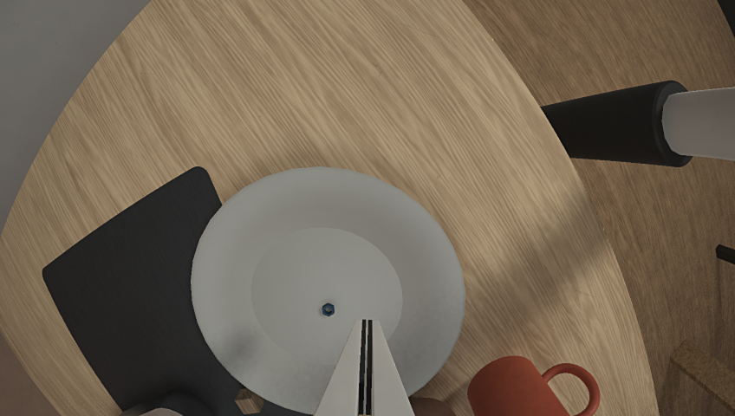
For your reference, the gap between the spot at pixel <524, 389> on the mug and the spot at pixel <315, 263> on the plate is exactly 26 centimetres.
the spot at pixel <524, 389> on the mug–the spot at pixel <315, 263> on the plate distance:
26 centimetres
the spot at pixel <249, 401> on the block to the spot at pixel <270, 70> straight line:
37 centimetres
